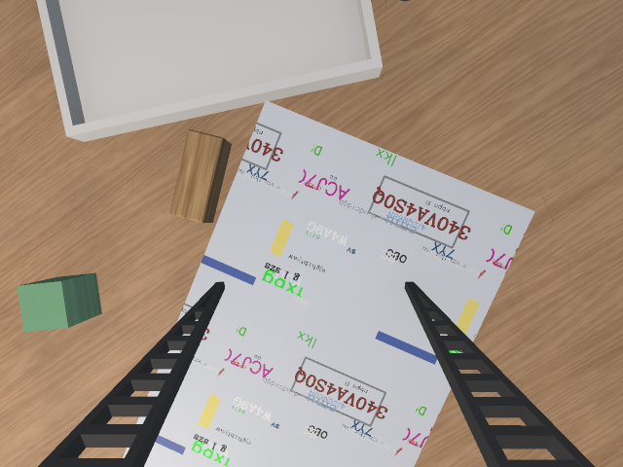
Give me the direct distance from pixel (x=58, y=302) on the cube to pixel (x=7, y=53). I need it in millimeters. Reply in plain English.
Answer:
Taking depth into account, pixel (x=58, y=302) on the cube and pixel (x=7, y=53) are 181 millimeters apart.
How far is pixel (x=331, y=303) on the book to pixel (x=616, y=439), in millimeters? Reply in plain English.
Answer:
Going straight from pixel (x=331, y=303) on the book to pixel (x=616, y=439) covers 216 millimeters.
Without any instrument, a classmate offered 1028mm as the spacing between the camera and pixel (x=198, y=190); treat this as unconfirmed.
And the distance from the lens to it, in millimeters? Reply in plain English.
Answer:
The z-distance from the camera to pixel (x=198, y=190) is 202 millimeters.
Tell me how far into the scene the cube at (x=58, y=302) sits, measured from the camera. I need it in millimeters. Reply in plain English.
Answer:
Along the camera's viewing axis, the cube at (x=58, y=302) is 201 millimeters out.
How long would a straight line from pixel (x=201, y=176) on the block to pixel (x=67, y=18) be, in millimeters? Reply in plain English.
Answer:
In the real scene, pixel (x=201, y=176) on the block and pixel (x=67, y=18) are separated by 148 millimeters, point to point.
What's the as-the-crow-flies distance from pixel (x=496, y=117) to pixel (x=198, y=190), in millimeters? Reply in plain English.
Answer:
The vector from pixel (x=496, y=117) to pixel (x=198, y=190) has a length of 198 millimeters.
